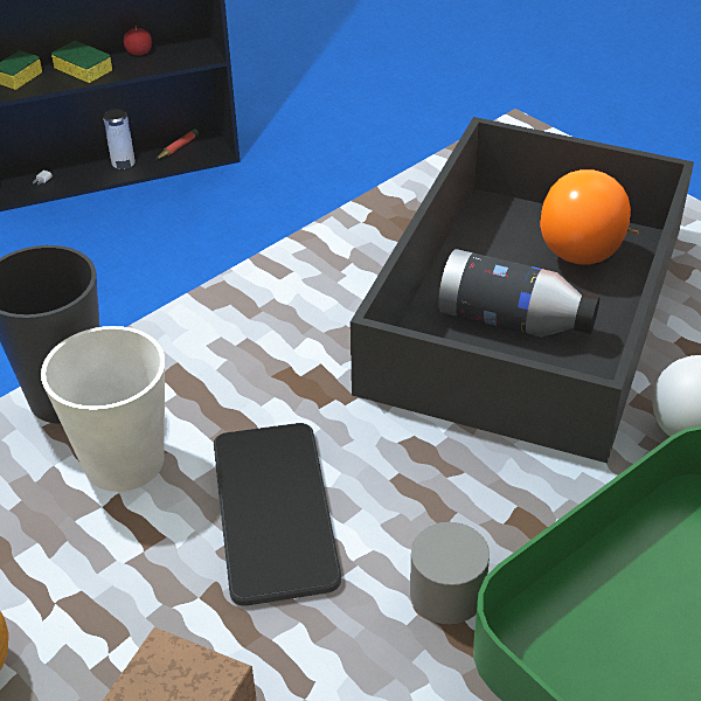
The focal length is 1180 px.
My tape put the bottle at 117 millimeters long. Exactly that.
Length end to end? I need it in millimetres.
117 millimeters
